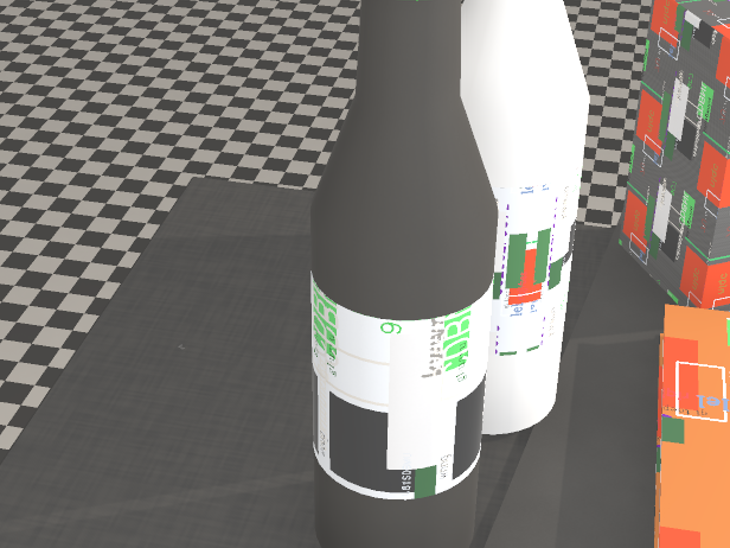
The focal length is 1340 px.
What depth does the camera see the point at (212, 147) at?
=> approx. 223.3 cm
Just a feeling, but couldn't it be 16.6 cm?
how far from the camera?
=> approx. 223.3 cm
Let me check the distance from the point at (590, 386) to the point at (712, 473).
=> approx. 8.2 cm
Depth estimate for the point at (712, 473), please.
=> approx. 50.1 cm
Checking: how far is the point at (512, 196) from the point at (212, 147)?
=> approx. 178.7 cm
